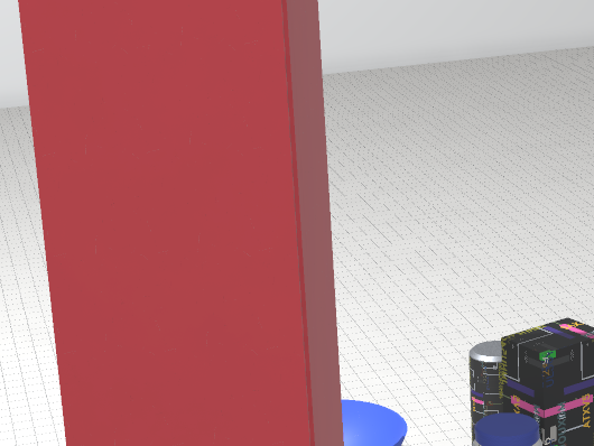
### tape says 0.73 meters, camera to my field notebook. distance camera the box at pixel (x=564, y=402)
1.71 meters.

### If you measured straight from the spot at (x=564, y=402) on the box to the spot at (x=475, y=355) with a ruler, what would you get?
0.11 meters.

